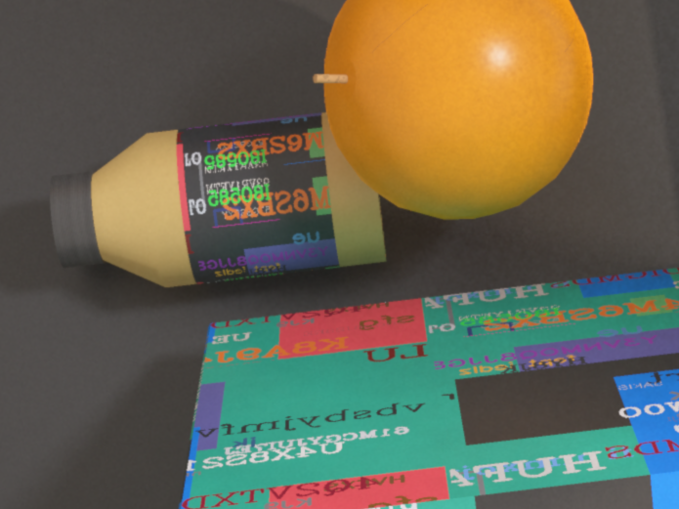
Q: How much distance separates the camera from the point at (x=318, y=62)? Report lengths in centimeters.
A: 74 cm
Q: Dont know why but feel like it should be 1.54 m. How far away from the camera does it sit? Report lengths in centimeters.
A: 74 cm
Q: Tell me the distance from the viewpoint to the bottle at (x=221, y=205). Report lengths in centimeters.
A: 68 cm
